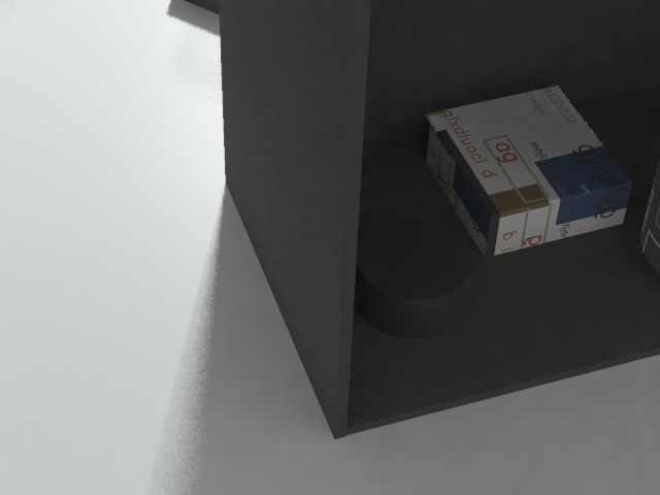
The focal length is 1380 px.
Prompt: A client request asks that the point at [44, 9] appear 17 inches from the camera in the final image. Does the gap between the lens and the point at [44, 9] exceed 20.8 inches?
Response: Yes

